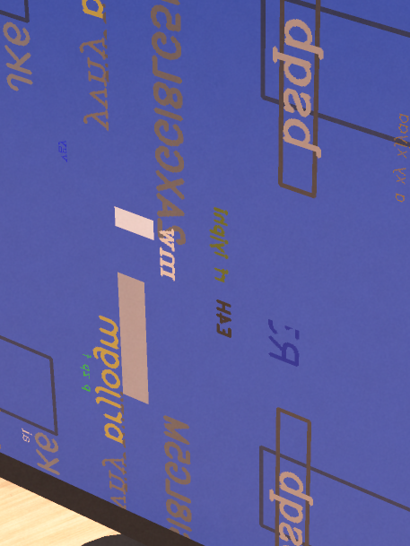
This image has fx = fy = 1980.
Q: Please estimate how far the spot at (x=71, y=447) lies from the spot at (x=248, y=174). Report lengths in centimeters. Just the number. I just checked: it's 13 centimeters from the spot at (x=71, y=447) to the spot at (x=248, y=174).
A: 13
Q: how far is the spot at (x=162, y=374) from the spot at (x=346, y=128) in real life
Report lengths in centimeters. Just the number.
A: 11
